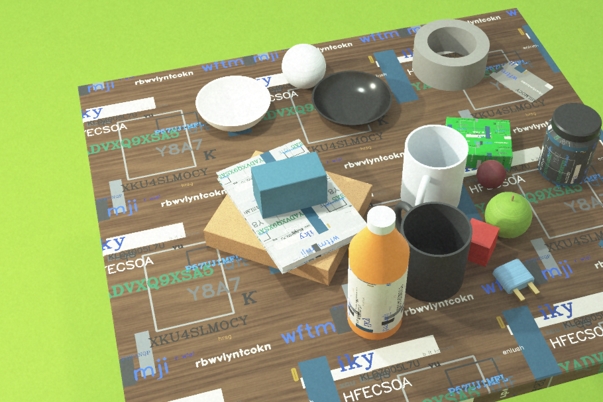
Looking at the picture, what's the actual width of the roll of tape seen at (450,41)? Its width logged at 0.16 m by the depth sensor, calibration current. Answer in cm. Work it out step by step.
Physical size = 16.0 cm (given)
There's nothing to calculate: the width is 16.0 cm.
